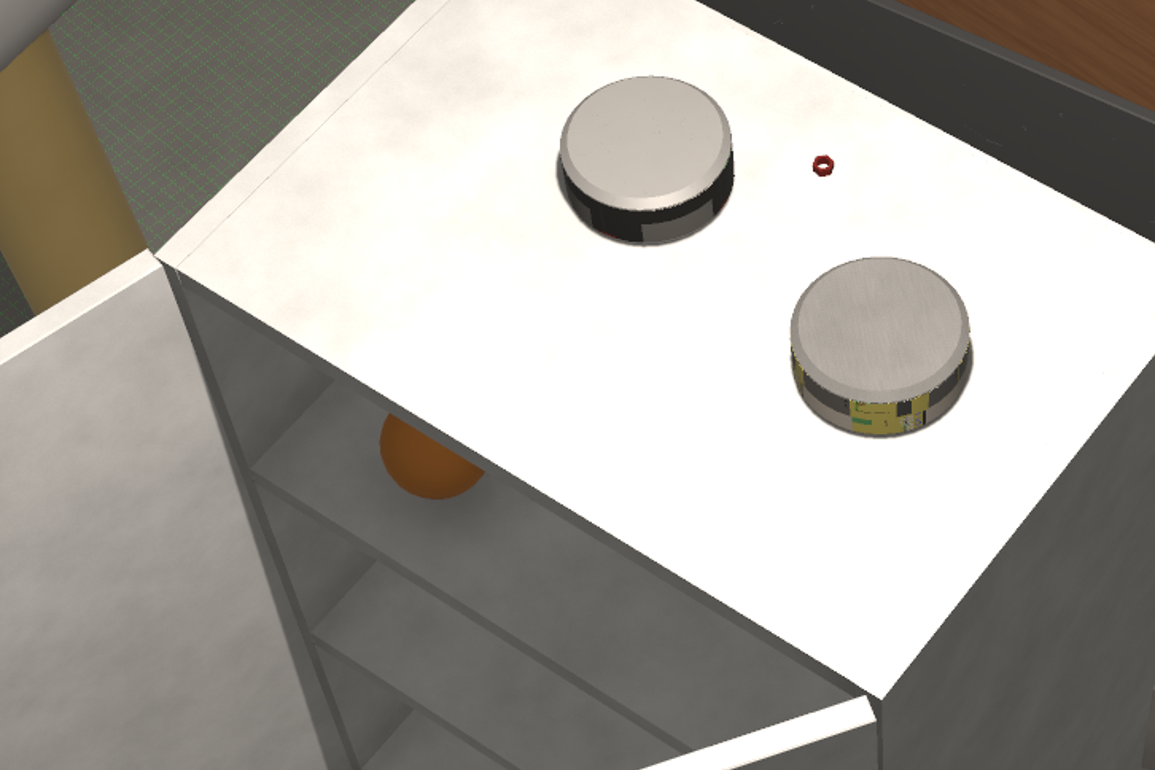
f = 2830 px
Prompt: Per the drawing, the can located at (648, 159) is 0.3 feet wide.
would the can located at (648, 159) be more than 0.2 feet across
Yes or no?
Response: Yes

